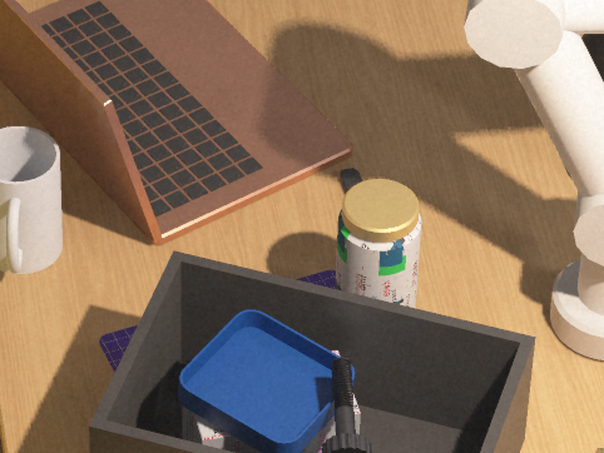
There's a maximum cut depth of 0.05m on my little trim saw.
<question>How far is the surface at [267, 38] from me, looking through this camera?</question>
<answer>3.14m</answer>
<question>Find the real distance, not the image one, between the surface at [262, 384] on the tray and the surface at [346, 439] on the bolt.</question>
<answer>0.11m</answer>
